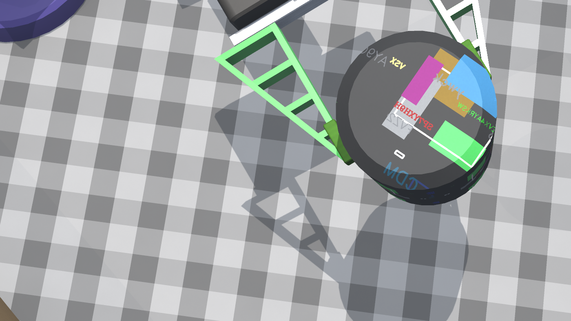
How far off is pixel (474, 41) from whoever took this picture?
Approximately 58.3 cm.
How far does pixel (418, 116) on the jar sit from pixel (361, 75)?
Approximately 3 cm.
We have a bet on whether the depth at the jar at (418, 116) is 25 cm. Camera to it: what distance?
Approximately 51.4 cm.
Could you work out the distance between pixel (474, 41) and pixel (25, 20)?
Approximately 45.3 cm.
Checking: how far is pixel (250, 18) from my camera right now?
Approximately 59 cm.
